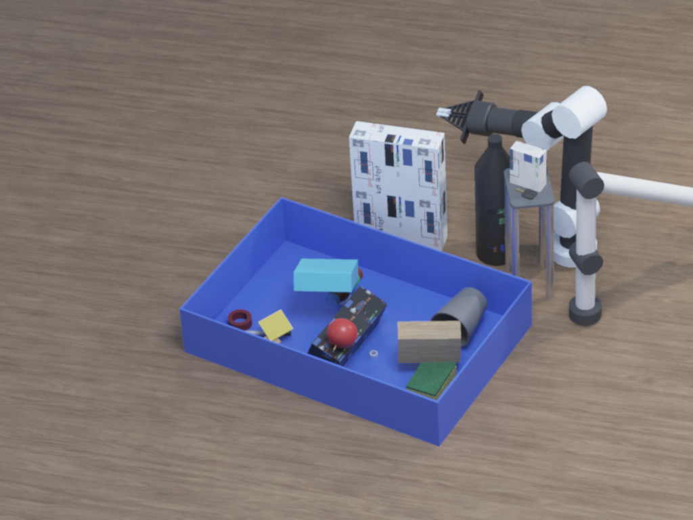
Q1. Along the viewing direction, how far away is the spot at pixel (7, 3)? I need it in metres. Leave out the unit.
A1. 6.44

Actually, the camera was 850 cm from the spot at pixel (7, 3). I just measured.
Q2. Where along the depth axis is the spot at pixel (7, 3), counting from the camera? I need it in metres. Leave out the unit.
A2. 8.5

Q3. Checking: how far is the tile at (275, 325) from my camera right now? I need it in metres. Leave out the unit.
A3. 7.19

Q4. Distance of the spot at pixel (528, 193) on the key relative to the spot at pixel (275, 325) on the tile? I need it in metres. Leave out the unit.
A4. 0.77

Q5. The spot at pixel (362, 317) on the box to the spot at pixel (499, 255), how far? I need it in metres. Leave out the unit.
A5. 0.49

